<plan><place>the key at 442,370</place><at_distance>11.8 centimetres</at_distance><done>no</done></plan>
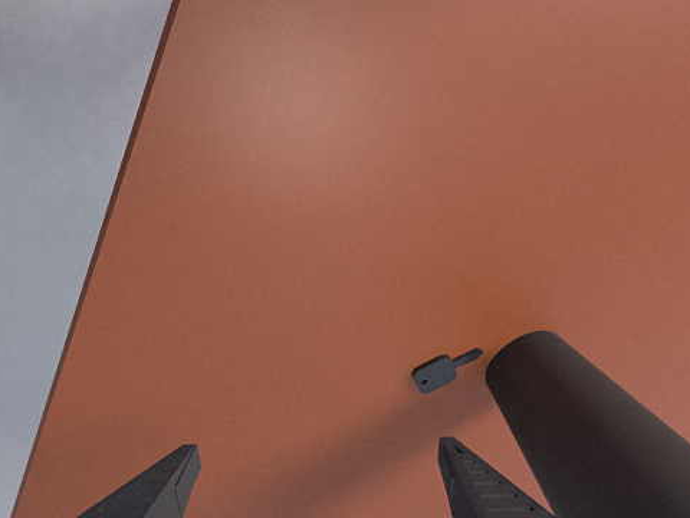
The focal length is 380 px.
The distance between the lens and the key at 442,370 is 22.1 centimetres.
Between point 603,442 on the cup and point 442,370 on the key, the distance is 8.3 centimetres.
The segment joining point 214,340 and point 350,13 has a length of 13.9 centimetres.
